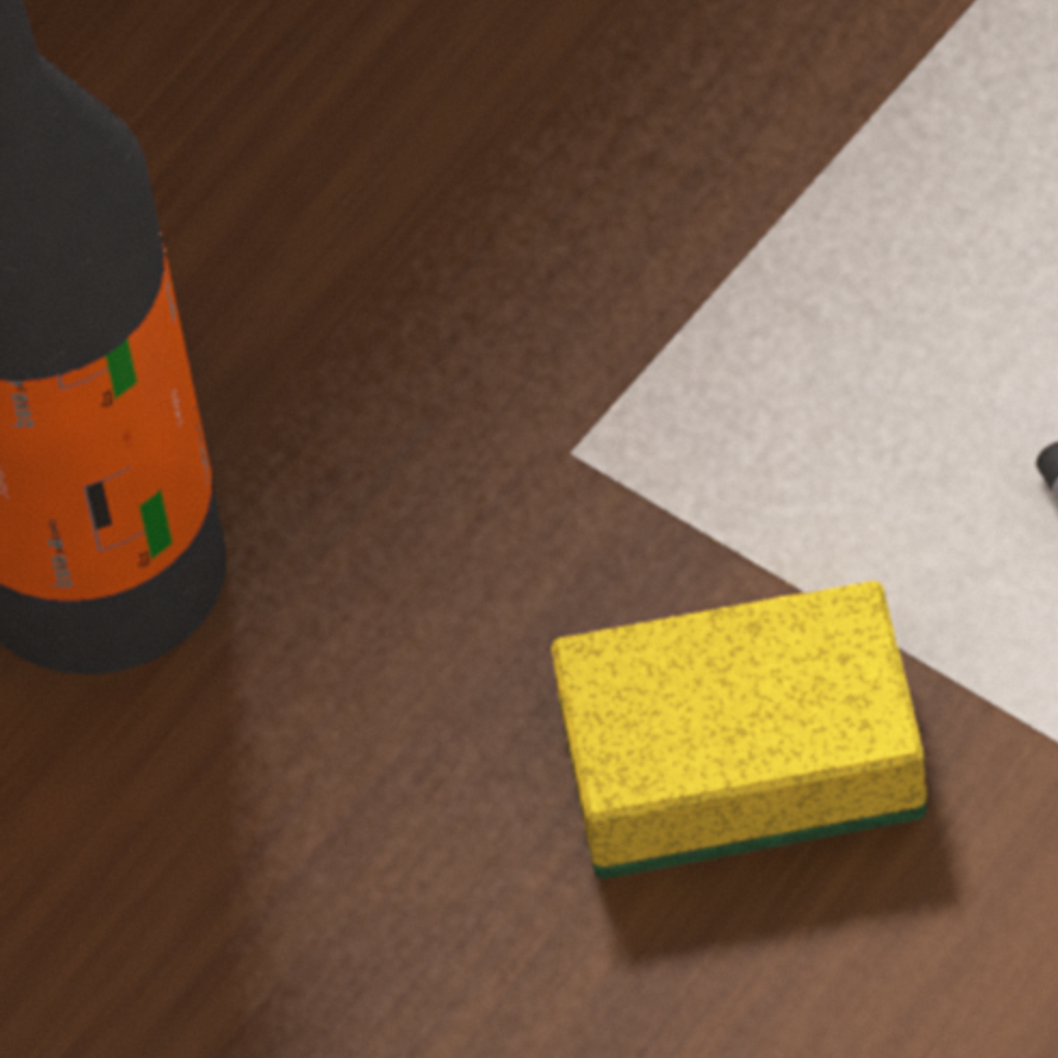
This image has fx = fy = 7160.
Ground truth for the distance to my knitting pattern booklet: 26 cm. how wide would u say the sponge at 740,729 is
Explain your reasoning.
Distance ≈ 204.4 cm
Edges: (572, 760), (909, 696)
Span in pixels = sqrt((909 - 572)^2 + (760 - 696)^2) = 343 px
Real span = distance * span in pixels / focal length = 204.4 * 343 / 7160 = 9.8 cm
